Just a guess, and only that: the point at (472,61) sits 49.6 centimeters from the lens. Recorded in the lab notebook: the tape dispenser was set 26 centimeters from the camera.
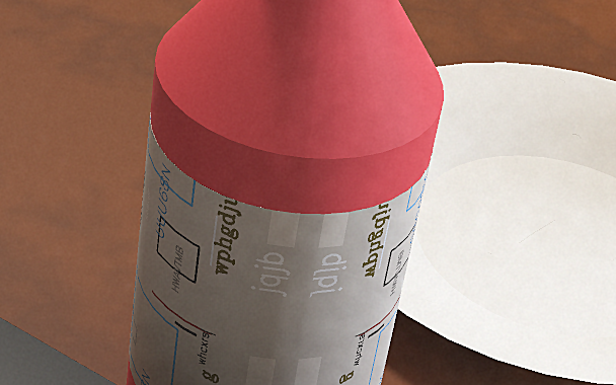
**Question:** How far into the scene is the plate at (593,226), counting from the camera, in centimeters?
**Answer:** Around 52.3 centimeters.

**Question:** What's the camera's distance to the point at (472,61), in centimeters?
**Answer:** 60.4 centimeters from the camera.

